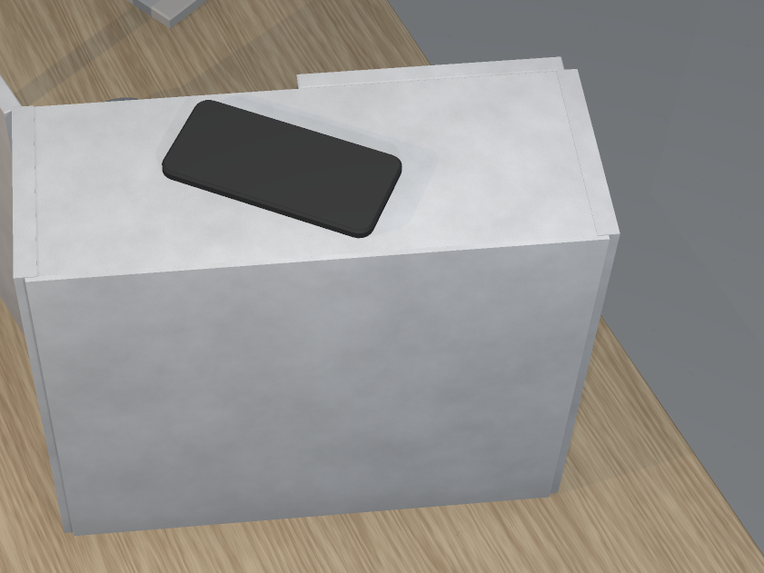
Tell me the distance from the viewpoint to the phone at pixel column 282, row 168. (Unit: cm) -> ~123 cm.
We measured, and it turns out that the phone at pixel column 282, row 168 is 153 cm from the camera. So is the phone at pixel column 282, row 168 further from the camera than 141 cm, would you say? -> Yes.
